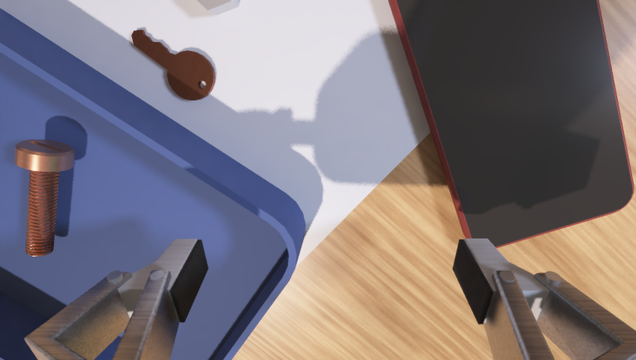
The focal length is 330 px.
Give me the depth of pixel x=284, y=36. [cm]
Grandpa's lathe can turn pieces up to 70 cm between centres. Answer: 15.4 cm
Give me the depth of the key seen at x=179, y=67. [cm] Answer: 15.9 cm
